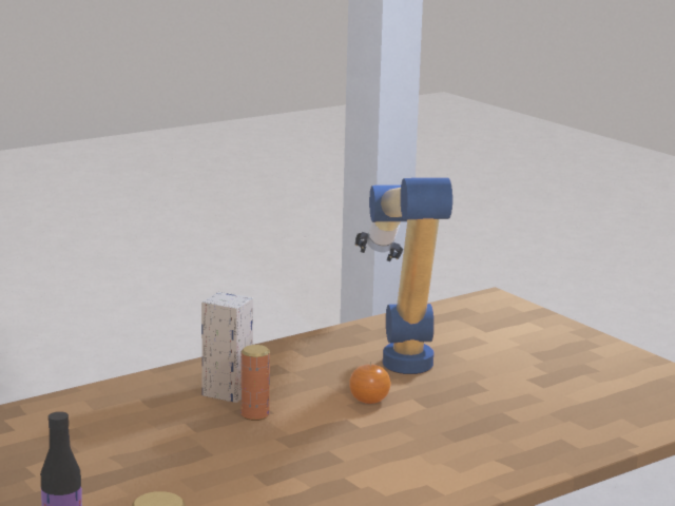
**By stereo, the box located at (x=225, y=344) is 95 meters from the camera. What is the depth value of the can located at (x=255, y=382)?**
About 2.66 meters.

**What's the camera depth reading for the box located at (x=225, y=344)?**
Roughly 2.74 meters. The 95 meters figure must have the wrong number or unit.

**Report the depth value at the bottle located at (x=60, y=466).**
Looks like 2.15 meters.

